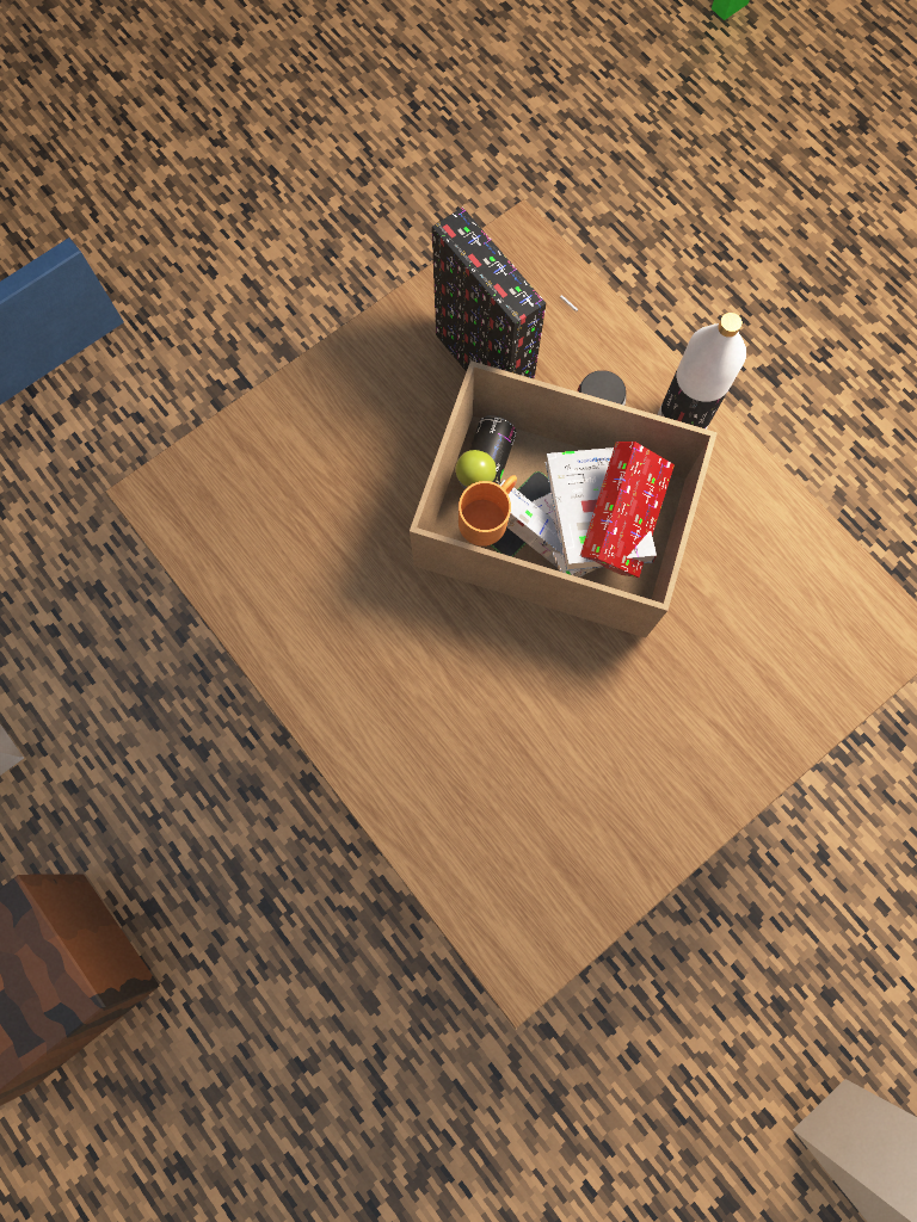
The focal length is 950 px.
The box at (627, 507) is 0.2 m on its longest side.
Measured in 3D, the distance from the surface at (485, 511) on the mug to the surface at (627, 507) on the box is 0.2 m.
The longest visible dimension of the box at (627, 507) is 0.2 m.
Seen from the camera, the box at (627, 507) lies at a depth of 1.5 m.
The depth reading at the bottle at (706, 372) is 1.5 m.
